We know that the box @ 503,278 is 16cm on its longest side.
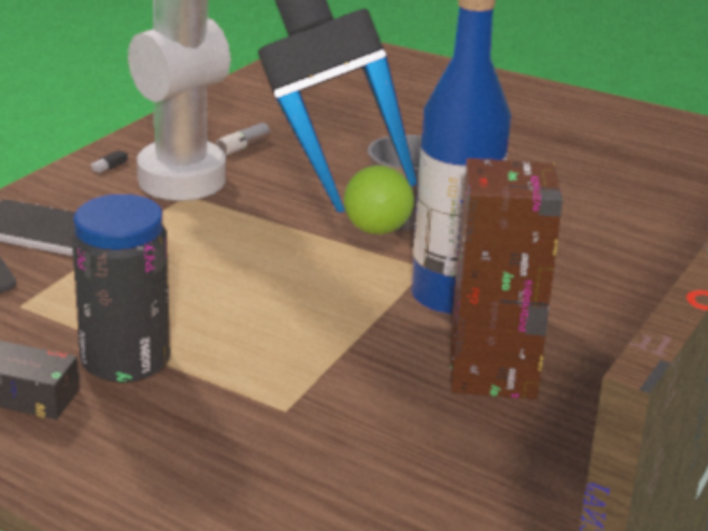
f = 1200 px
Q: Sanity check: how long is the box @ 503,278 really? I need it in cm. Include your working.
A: True span = 16.0 cm (your figure)
There's nothing to calculate: the length is 16.0 cm.
